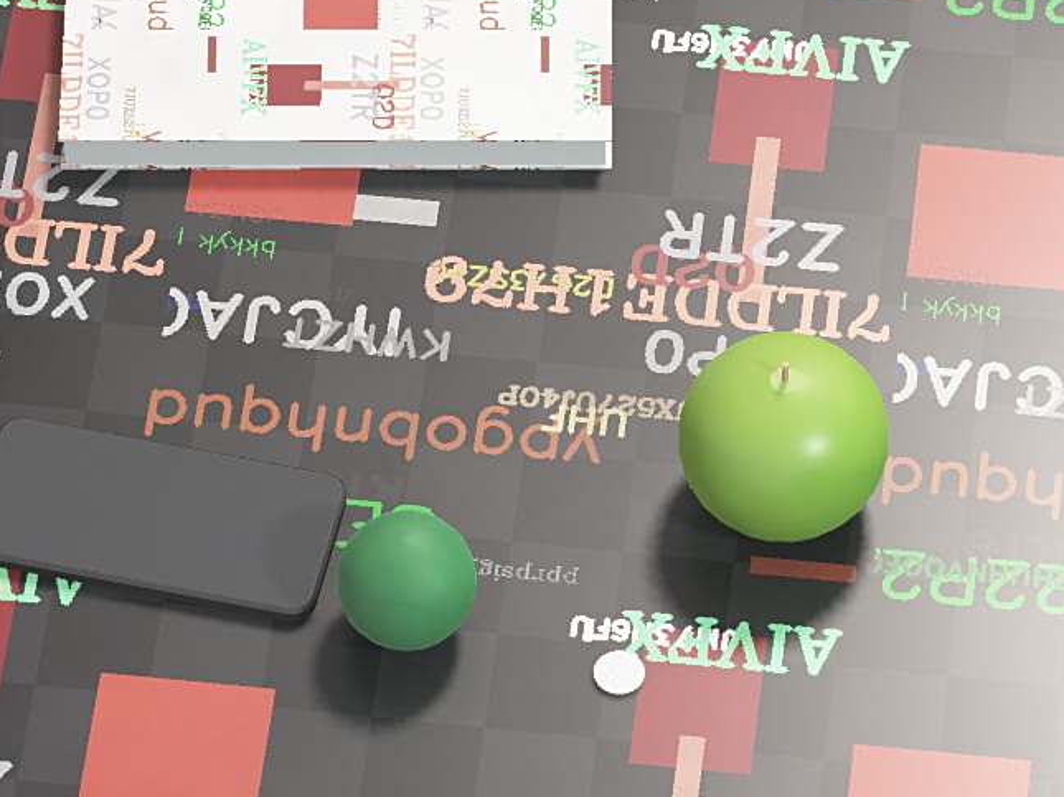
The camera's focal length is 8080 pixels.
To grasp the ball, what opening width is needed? approximately 0.05 meters
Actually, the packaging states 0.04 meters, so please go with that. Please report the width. 0.04 meters
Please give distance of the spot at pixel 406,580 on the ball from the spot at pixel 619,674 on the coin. approximately 0.07 meters
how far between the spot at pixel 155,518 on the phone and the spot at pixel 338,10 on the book approximately 0.19 meters
